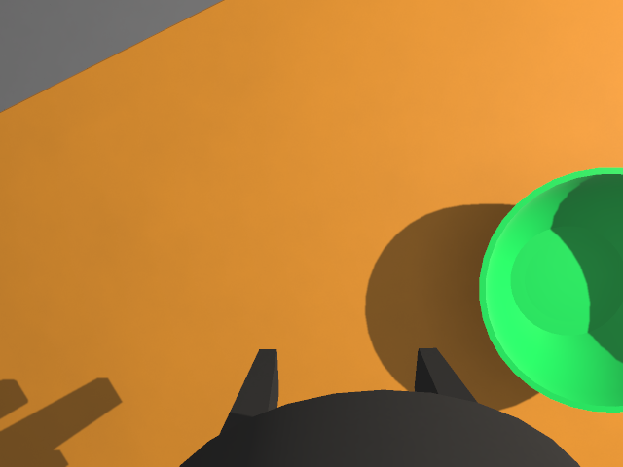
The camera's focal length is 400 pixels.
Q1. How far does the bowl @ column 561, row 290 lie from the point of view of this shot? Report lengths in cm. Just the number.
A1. 22.1

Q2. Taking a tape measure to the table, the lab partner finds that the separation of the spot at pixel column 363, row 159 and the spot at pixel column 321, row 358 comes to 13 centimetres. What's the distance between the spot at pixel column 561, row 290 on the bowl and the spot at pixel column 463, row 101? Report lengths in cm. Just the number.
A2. 12.7

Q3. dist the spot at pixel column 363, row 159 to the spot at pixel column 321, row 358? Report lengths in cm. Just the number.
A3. 13

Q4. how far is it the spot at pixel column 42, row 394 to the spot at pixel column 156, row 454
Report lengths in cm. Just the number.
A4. 9.1

